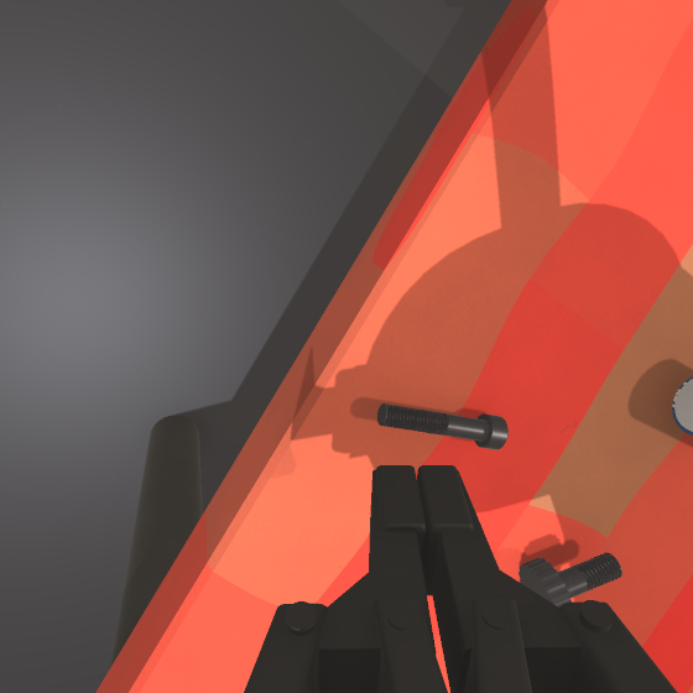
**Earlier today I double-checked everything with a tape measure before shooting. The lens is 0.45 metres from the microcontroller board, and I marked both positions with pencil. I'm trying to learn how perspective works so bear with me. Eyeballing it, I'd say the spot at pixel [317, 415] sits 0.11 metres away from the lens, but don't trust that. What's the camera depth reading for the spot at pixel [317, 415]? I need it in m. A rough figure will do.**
0.14

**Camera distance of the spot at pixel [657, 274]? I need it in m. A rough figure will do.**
0.16

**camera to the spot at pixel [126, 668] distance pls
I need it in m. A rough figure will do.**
0.16

